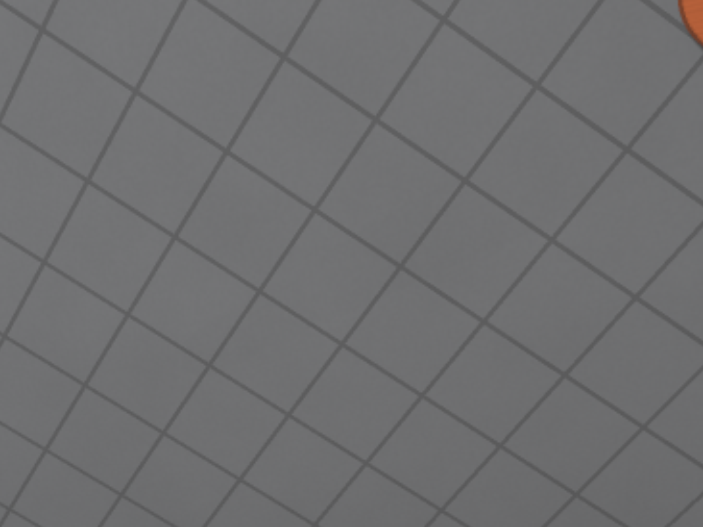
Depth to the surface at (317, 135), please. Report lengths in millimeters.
119 millimeters

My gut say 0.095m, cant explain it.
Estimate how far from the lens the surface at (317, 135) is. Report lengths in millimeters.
119 millimeters

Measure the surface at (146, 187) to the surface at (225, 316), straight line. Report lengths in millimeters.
27 millimeters

